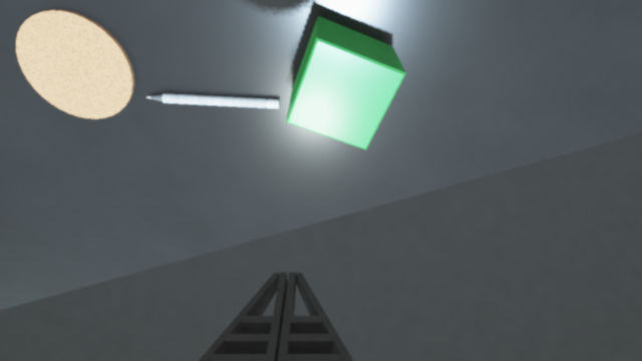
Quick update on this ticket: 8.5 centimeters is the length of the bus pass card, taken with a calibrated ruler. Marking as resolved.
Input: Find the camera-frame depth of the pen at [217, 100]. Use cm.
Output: 31.6
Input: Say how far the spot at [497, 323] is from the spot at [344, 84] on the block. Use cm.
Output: 220.1
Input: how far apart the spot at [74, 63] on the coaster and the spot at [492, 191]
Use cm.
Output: 153
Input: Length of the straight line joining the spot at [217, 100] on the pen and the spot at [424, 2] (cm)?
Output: 17.9
